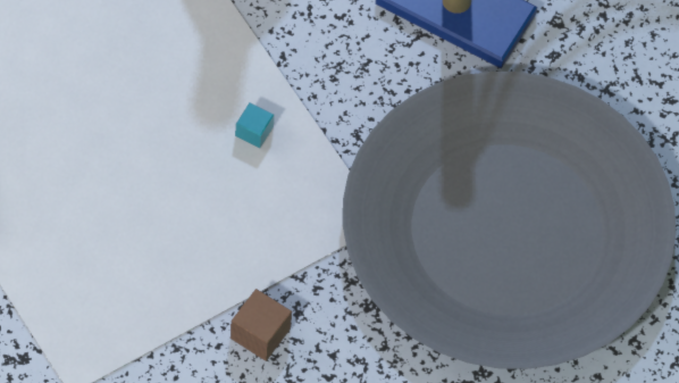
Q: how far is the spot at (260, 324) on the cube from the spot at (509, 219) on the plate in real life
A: Looks like 0.21 metres.
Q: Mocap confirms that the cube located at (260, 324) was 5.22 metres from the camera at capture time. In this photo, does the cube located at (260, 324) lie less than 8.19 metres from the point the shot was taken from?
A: Yes
